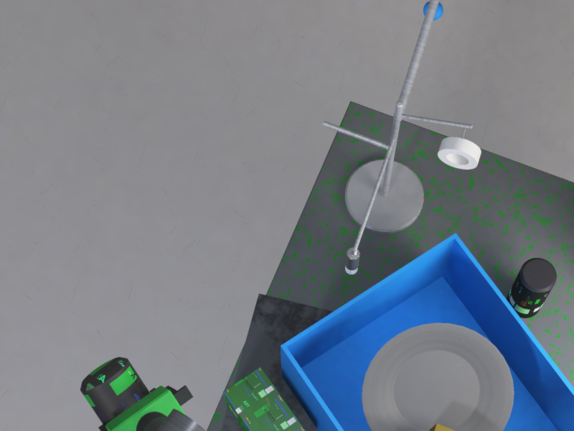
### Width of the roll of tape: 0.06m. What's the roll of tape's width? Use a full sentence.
In reality, the roll of tape is 0.06m wide.

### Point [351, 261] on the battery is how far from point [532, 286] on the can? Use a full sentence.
The distance from point [532, 286] on the can to point [351, 261] on the battery is 0.29m.

